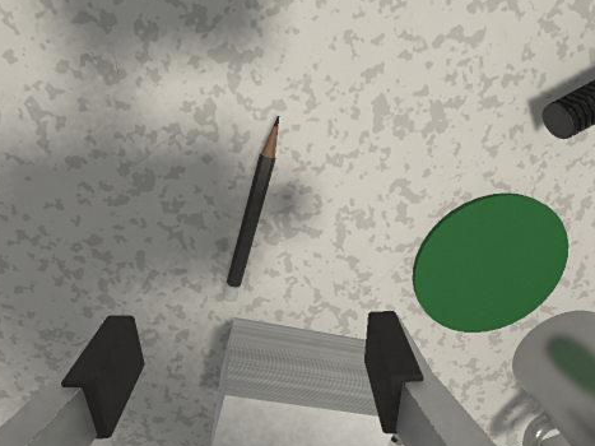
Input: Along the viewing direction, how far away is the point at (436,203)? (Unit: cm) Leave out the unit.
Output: 21
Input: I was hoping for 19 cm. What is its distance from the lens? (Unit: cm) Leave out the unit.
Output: 21
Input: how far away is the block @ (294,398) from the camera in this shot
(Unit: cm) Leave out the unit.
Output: 19
